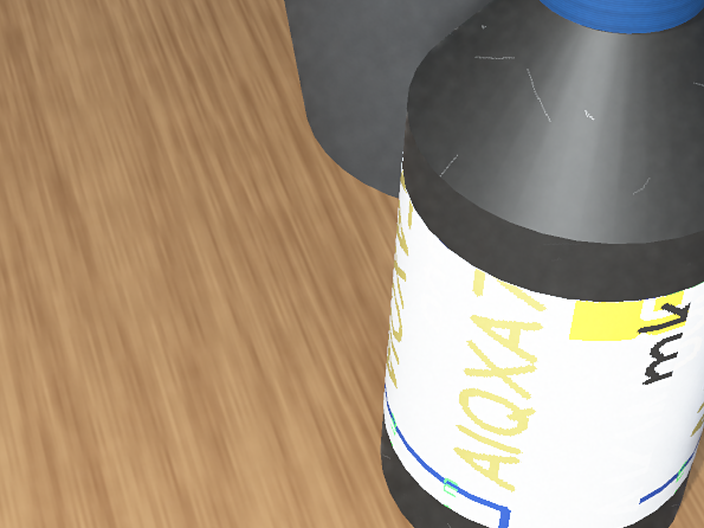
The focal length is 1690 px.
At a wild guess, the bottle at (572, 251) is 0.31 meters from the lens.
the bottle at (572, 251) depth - 0.276 meters
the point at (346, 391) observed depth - 0.375 meters
